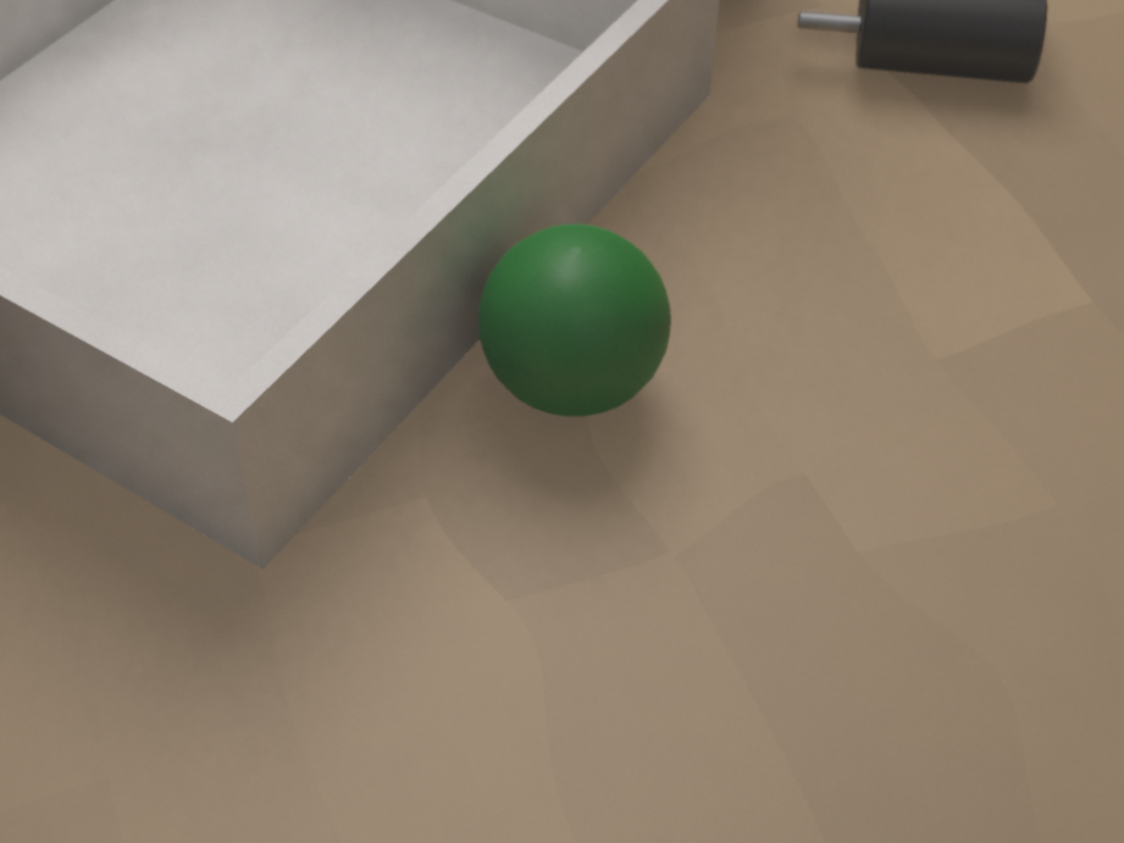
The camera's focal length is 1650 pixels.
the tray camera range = 40.6 centimeters
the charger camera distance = 40.9 centimeters
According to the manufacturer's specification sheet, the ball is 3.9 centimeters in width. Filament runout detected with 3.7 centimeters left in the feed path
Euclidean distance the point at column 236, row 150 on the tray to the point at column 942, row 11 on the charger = 18.1 centimeters
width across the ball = 3.9 centimeters
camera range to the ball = 32.5 centimeters
